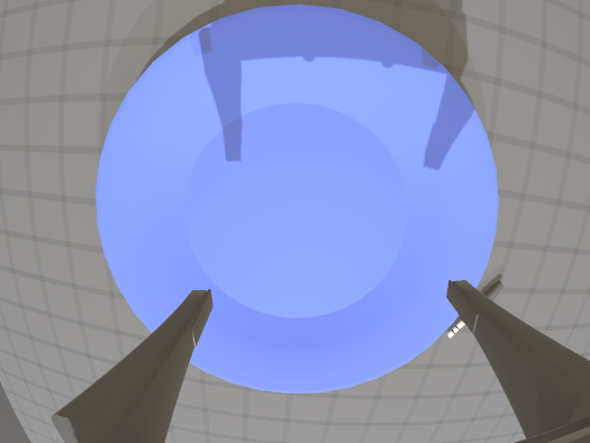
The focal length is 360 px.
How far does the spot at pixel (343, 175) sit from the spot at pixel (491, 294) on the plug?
4.8 in
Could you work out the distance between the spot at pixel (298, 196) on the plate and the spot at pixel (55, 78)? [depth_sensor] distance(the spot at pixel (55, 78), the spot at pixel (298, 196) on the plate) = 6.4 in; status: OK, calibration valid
6.4 in
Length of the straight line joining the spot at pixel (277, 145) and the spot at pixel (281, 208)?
1.3 in
